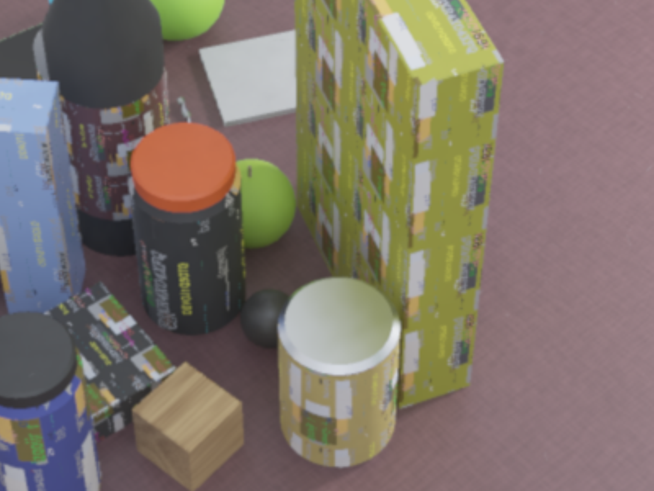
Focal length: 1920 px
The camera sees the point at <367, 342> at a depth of 1.16 m.
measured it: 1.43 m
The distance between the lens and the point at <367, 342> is 1.43 m.
